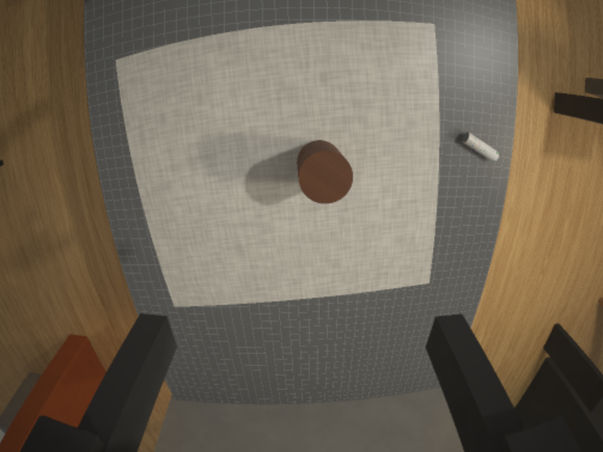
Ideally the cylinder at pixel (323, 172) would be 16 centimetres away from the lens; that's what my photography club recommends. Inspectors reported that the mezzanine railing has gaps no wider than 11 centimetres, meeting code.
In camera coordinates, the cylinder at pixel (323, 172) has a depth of 35 centimetres.
